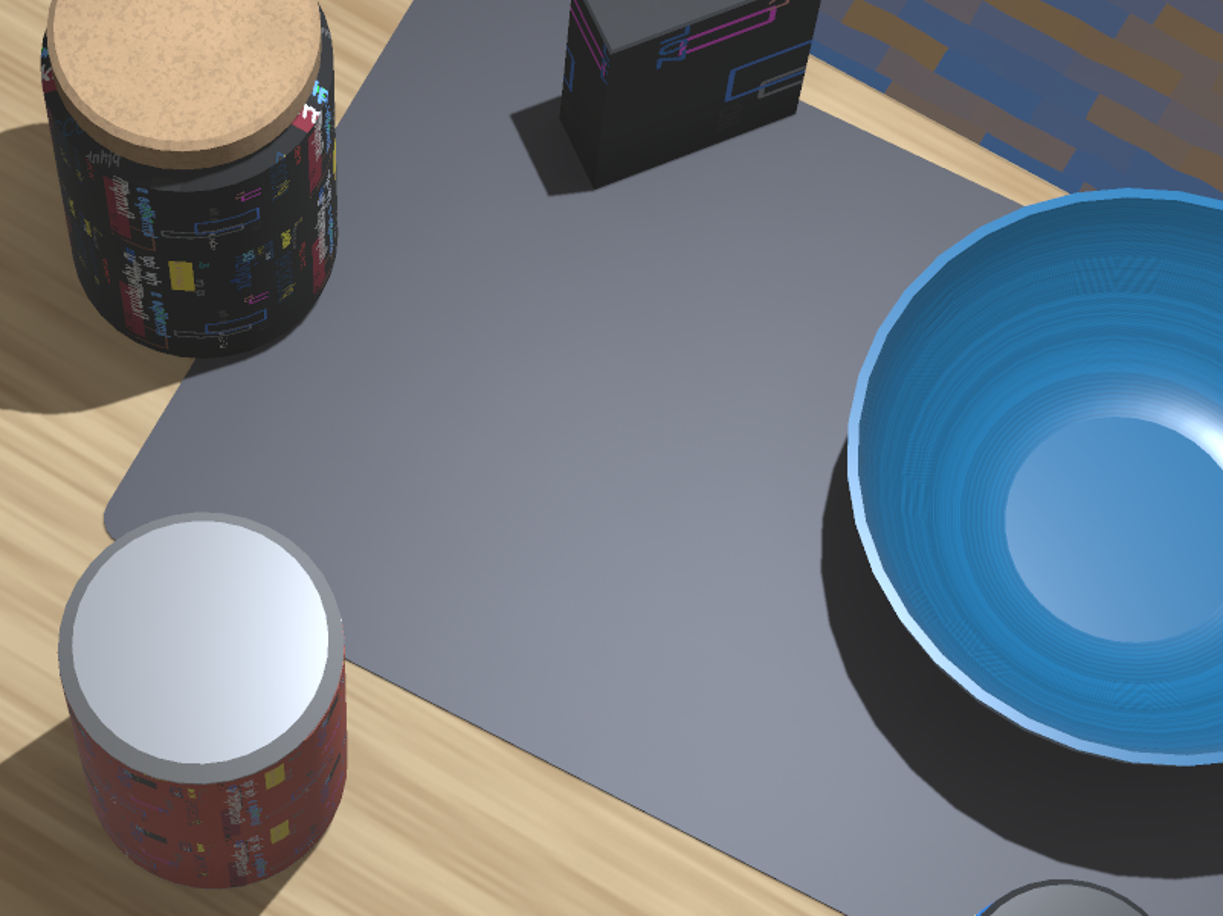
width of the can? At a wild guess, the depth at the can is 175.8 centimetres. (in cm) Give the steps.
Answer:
Distance from the camera: about 97.1 cm
Opposite edges: (71, 718), (344, 683)
Apparent size = sqrt((344 - 71)^2 + (718 - 683)^2) = 275 px
Focal length: about 3790 px
Actual size = distance from the camera * apparent size / focal length = 97.1 * 275 / 3790 = 7.0 cm
